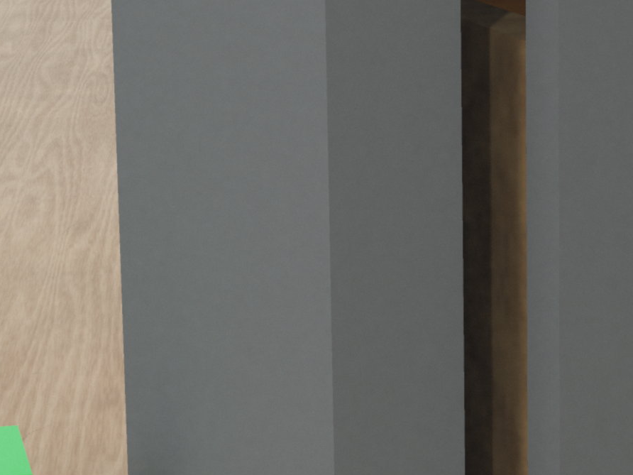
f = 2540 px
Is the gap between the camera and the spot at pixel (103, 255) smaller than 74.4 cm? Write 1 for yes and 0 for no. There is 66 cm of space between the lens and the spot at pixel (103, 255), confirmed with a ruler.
1.
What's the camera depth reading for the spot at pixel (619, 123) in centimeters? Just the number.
23.8
